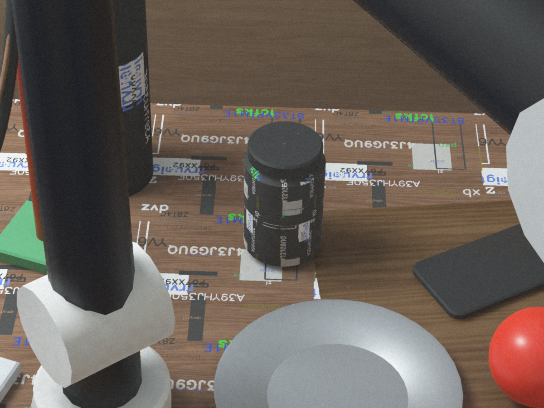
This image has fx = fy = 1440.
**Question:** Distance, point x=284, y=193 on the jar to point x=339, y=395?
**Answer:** About 0.183 m.

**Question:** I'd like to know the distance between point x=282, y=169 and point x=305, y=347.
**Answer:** About 0.155 m.

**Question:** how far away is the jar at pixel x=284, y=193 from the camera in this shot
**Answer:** About 1.256 m.

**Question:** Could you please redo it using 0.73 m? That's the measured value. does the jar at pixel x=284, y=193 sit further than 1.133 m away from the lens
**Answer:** No.

